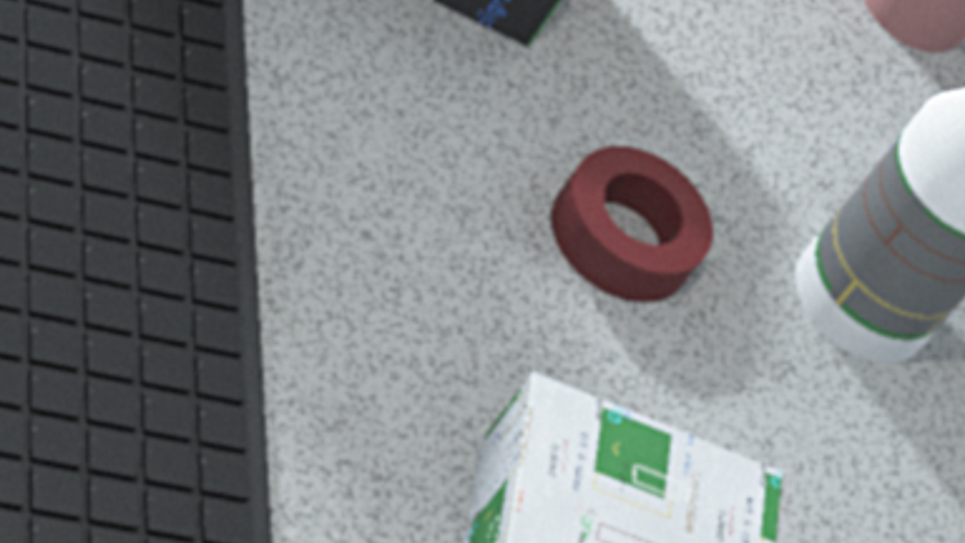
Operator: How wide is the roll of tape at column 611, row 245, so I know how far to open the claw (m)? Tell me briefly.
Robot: roughly 0.06 metres
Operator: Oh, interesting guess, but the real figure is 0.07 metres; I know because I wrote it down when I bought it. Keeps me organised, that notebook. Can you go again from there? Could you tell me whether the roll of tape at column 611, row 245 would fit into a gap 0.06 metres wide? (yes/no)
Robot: no
